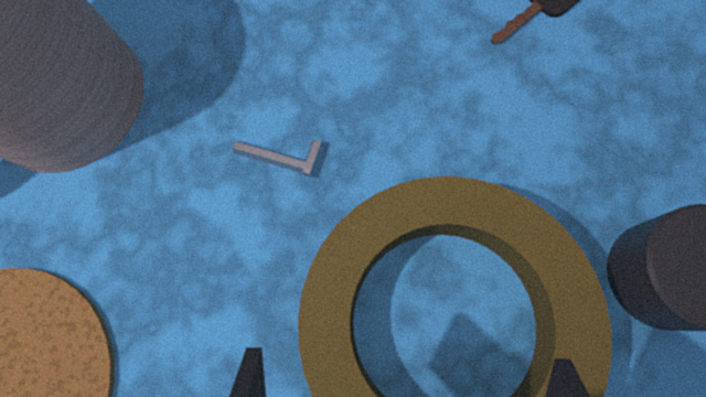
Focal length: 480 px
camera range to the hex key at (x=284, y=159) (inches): 8.6
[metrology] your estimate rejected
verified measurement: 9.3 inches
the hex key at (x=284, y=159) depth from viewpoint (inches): 9.3
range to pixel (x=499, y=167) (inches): 9.2
